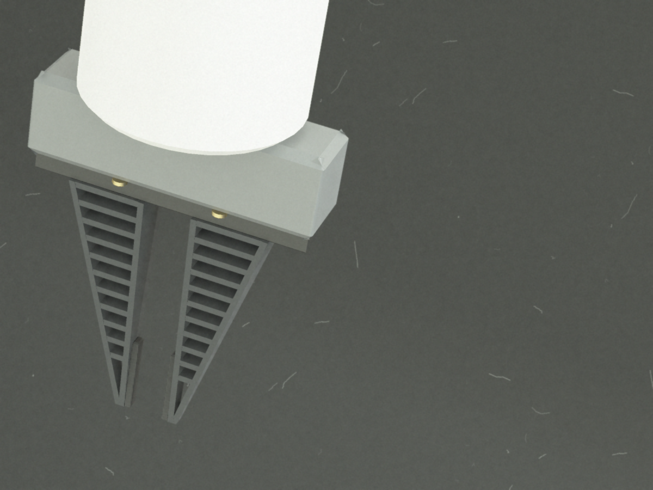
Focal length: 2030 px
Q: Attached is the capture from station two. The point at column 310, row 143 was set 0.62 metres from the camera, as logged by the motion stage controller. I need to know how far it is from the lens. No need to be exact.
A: According to the information above, 0.62 metres.
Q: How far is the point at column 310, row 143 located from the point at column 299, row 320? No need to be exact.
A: It comes to 1.07 metres.
